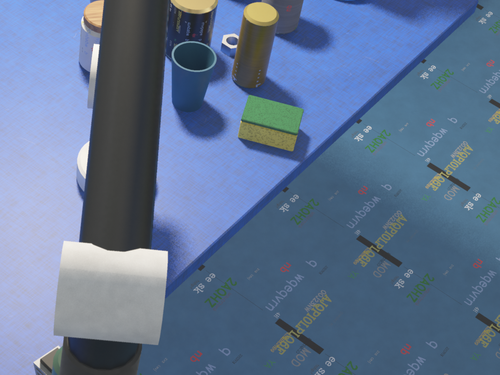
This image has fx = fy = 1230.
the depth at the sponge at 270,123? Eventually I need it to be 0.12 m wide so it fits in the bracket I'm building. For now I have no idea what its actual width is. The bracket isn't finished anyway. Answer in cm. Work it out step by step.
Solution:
Physical size ≈ 8.5 cm
Endpoints: (242, 115), (298, 130)
Size in the image = √((298 − 242)² + (130 − 115)²) = 58 px
Distance = focal length × physical size / size in the image = 1230 × 8.5 / 58 = 180.3 cm
